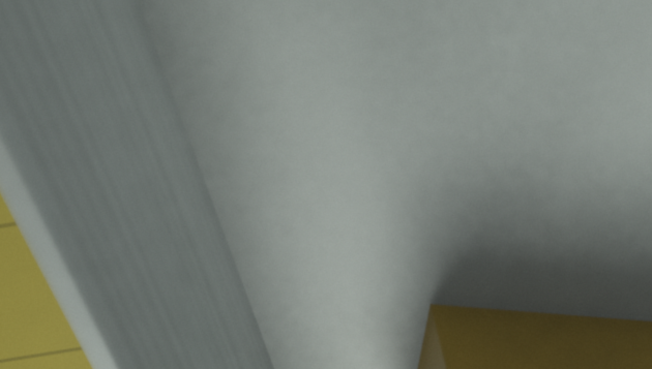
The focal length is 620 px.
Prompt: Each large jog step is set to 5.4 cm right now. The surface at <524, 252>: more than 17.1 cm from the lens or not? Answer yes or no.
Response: no

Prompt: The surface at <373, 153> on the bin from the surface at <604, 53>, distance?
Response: ~4.8 cm

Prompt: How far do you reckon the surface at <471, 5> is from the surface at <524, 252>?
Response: That's roughly 5.4 cm.

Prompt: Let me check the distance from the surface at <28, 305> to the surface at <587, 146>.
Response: About 12.6 cm, straight-line.

